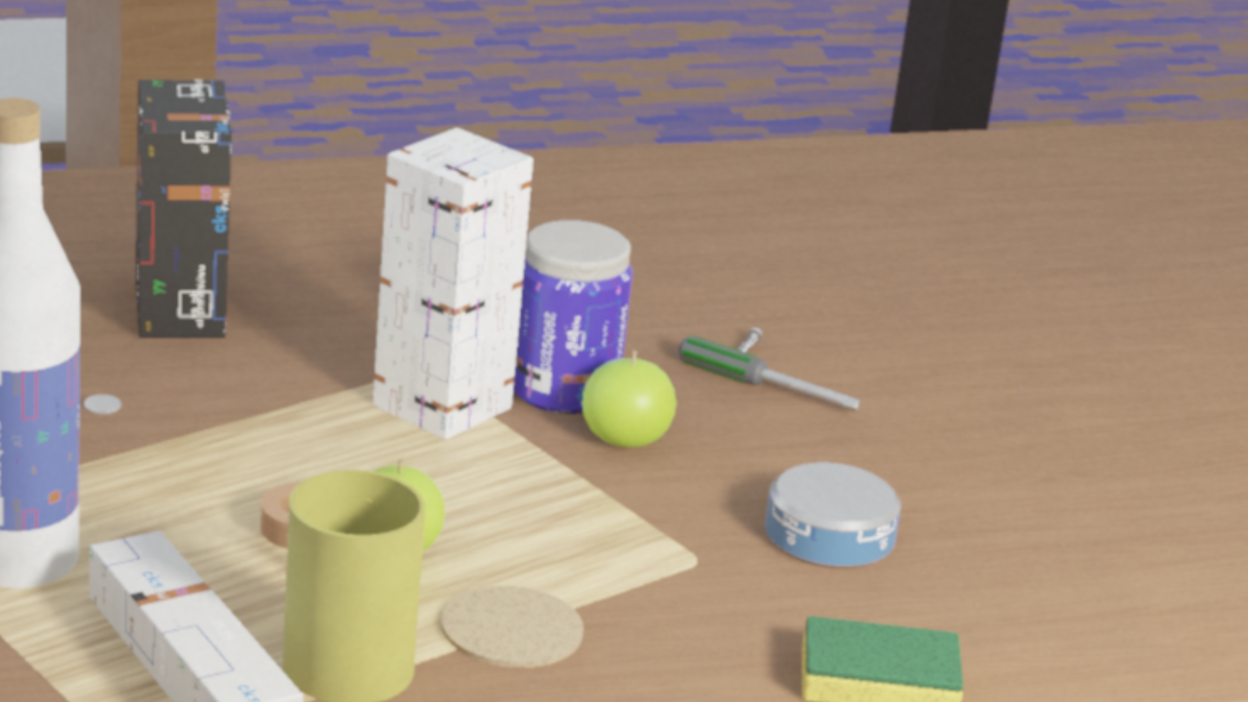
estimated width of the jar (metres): 0.07
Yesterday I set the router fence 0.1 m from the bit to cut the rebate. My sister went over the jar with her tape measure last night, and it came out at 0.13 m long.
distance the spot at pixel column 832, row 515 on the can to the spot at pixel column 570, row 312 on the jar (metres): 0.24
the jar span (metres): 0.13
